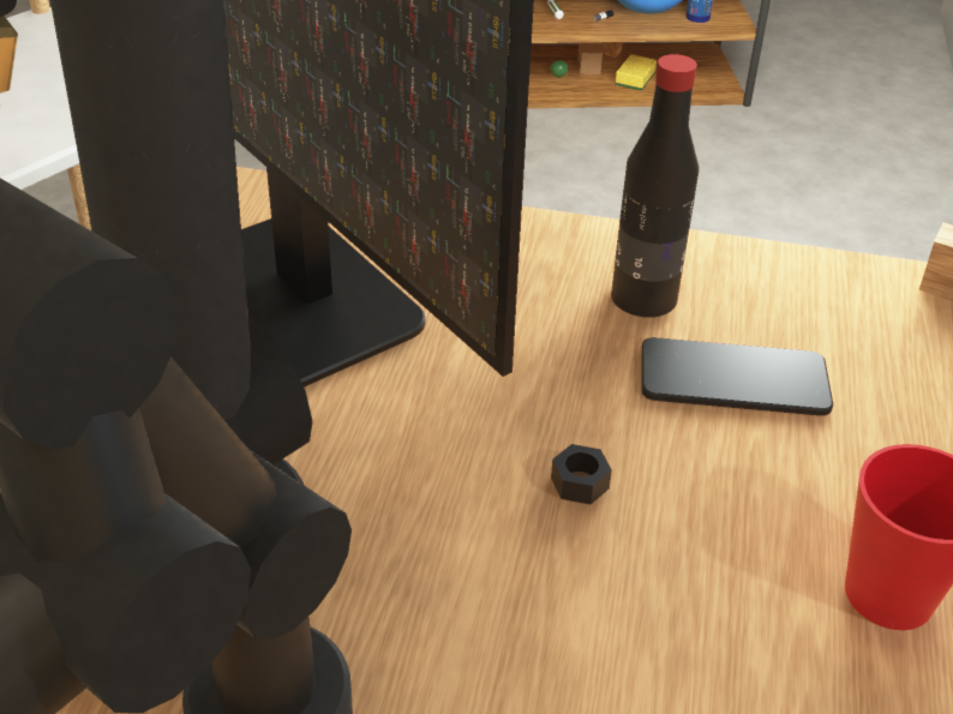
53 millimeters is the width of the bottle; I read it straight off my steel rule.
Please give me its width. 53 millimeters
